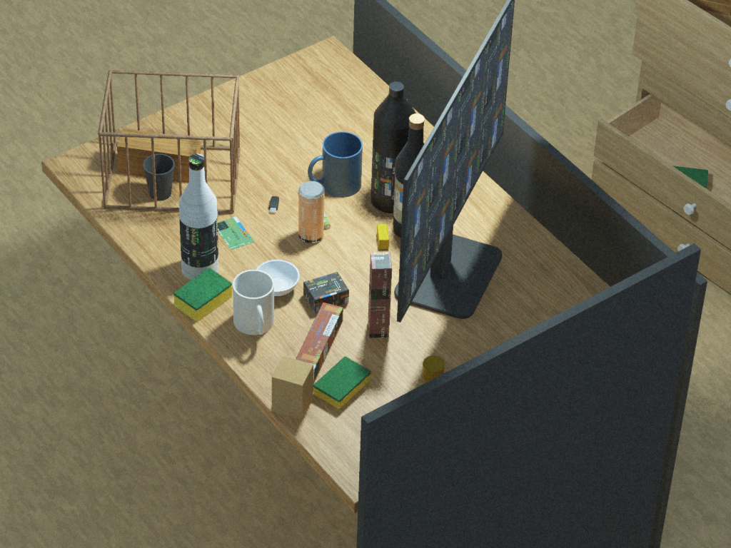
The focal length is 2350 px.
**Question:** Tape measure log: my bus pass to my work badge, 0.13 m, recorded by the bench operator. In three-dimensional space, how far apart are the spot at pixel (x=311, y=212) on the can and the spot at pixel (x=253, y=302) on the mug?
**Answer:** 0.28 m.

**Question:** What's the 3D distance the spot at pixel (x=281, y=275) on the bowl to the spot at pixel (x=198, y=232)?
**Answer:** 0.21 m.

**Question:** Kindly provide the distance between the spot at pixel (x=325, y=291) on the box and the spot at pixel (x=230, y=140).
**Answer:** 0.37 m.

